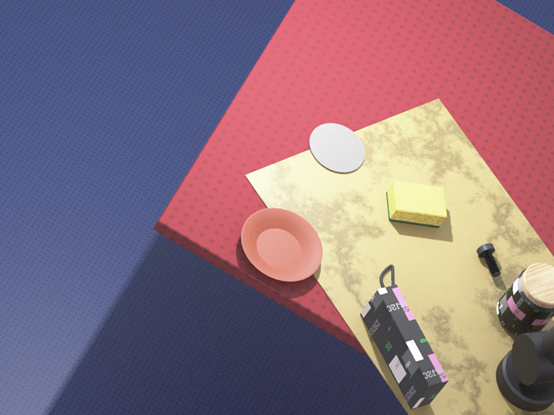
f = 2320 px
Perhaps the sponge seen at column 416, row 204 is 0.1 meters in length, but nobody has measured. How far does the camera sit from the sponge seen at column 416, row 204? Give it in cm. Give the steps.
Physical size: about 10.1 cm
Edges: (387, 200), (446, 208)
Size in the image = sqrt((446 - 387)^2 + (208 - 200)^2) = 60 px
Depth = focal length * physical size / size in the image = 2320 * 10.1 / 60 = 390.5 cm
